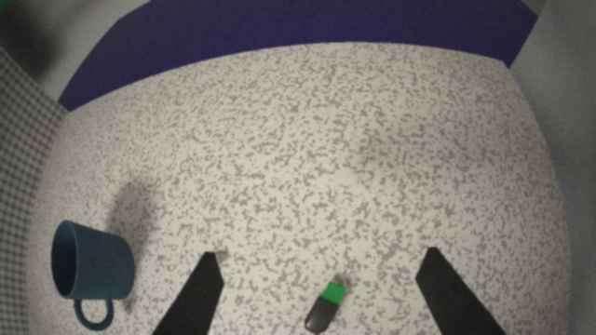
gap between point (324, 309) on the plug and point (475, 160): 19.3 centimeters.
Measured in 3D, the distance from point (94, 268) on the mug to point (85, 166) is 23.3 centimeters.
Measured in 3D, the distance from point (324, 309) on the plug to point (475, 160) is 19.3 centimeters.
